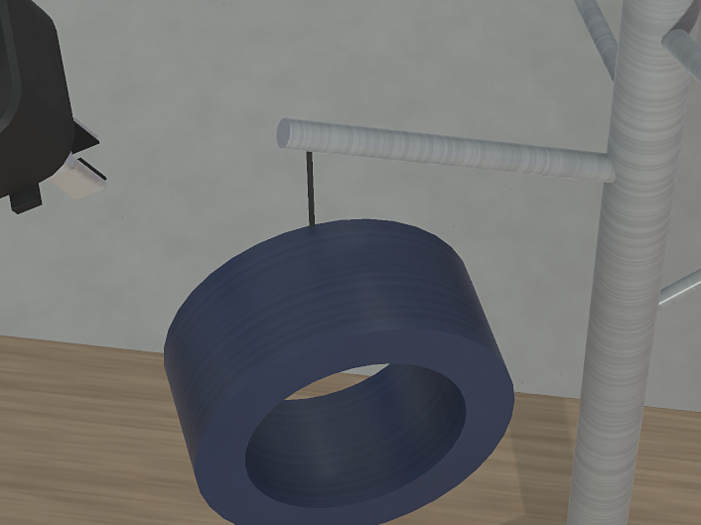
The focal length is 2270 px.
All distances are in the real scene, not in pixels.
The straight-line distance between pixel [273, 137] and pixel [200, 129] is 3.2 inches.
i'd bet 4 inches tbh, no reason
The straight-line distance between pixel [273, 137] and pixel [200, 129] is 3.2 inches.
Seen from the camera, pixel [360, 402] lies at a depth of 31.7 inches.
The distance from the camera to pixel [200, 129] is 97.7 inches.
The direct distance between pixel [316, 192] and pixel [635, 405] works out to 62.3 inches.
